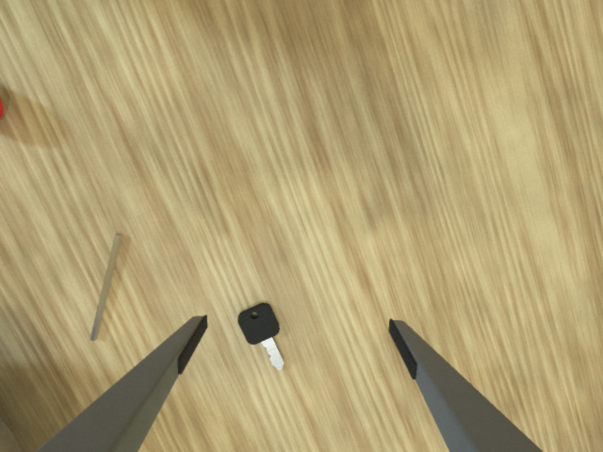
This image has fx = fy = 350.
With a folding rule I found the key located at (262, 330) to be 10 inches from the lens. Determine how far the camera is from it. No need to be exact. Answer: 10 inches
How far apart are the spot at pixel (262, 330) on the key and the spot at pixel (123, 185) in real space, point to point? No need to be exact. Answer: 5 inches
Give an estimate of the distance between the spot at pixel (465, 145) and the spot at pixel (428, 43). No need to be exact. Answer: 3 inches
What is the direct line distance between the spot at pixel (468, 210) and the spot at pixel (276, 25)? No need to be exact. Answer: 7 inches
